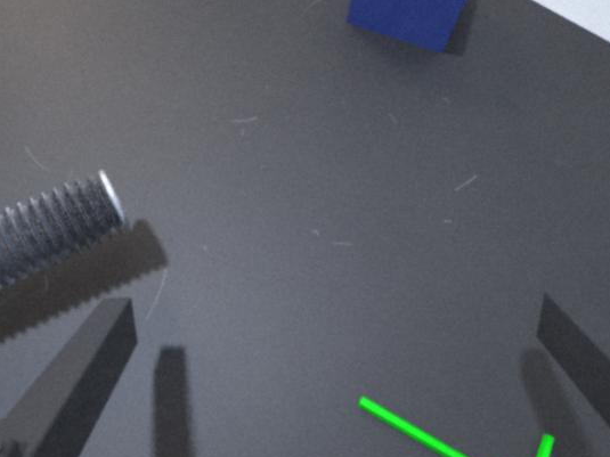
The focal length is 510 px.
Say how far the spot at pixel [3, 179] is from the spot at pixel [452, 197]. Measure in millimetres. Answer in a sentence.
I'd say 156 mm.
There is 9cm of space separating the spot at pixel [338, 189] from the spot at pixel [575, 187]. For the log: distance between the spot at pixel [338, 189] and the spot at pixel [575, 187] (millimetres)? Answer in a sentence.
It's 90 mm.
